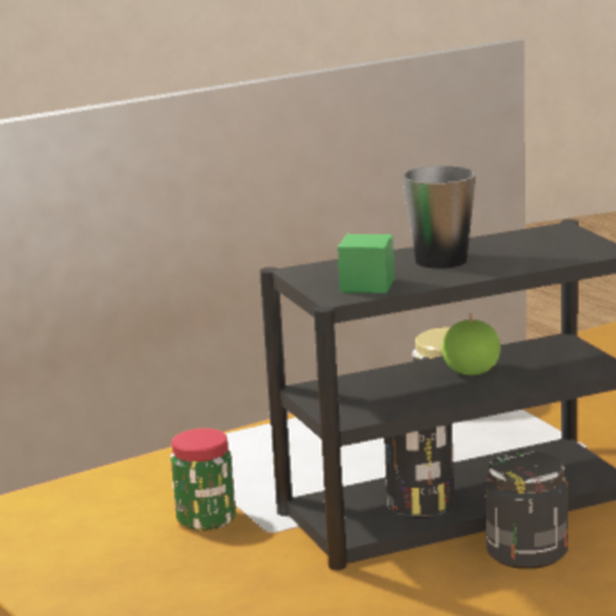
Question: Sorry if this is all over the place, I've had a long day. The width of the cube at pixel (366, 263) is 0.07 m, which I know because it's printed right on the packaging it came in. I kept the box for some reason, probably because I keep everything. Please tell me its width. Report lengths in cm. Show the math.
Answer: Physical size ≈ 7.0 cm, as given
Answer: 7.0 cm
